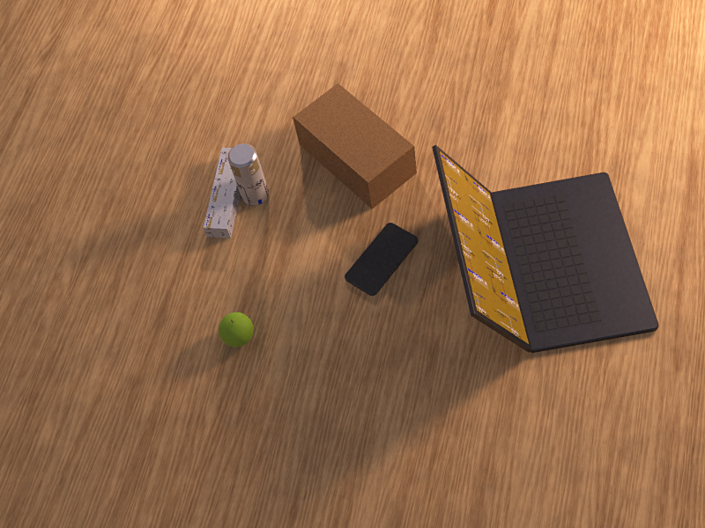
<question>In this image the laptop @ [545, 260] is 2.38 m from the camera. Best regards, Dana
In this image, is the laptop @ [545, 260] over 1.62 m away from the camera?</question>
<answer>Yep</answer>
